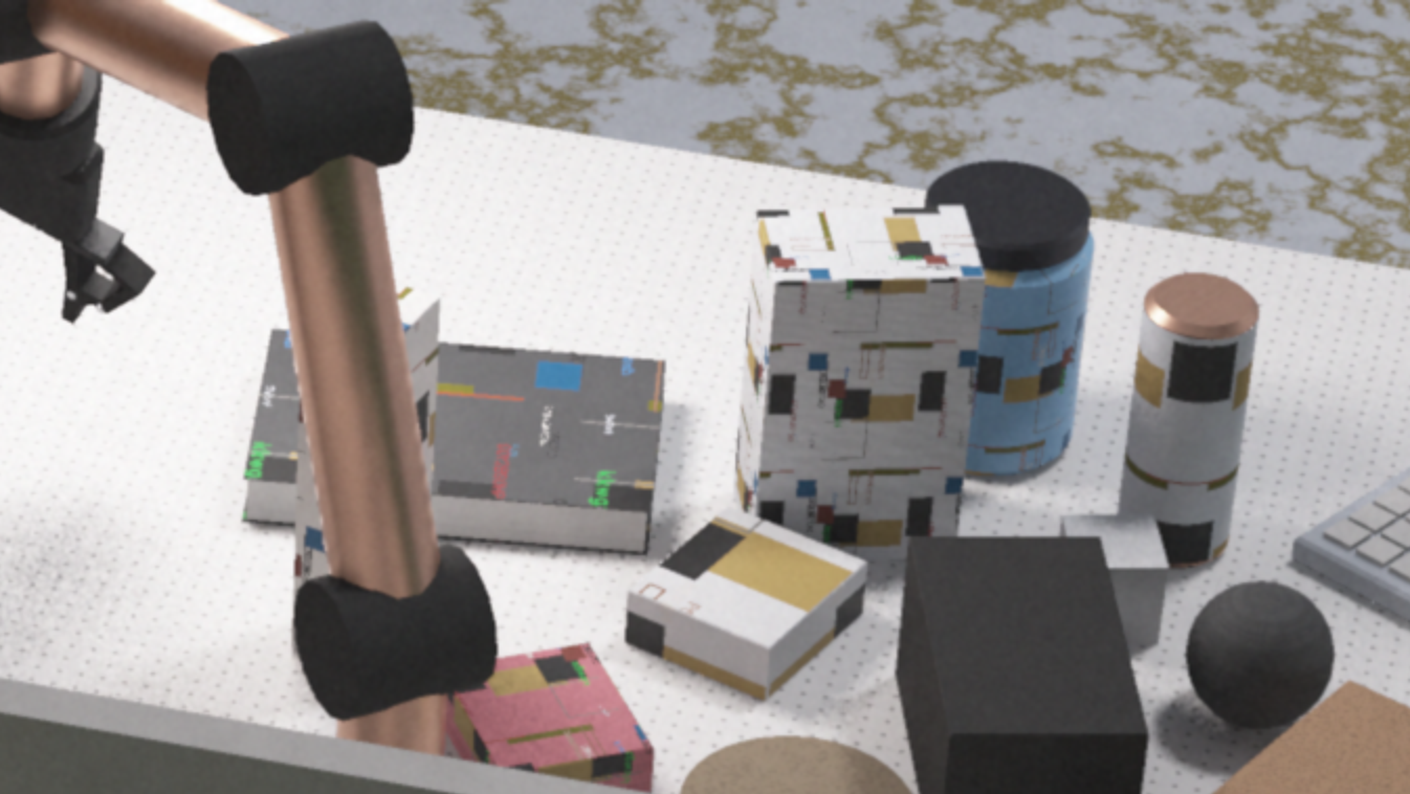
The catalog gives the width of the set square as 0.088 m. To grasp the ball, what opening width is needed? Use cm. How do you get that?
Depth ≈ 306.4 cm
Edge pixels: (1186, 654), (1333, 654)
Size in pixels = 1333 - 1186 = 147 px
Focal length ≈ 6880 px
Real size = depth * size in pixels / focal length = 306.4 * 147 / 6880 = 6.5 cm
